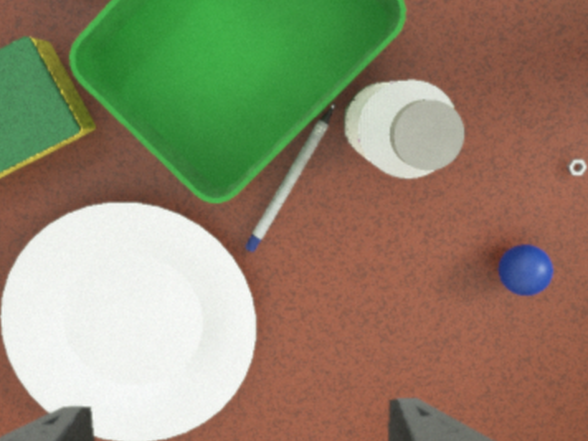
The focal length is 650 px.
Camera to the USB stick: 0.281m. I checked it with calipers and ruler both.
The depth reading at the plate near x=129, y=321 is 0.433m.
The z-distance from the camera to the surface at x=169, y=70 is 0.403m.
